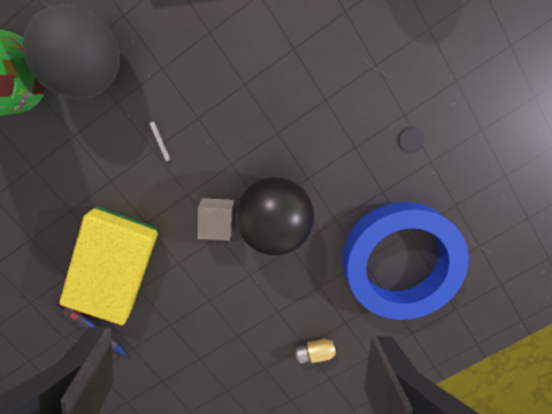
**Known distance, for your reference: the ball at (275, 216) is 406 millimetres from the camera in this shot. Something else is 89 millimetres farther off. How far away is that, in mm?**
495 millimetres

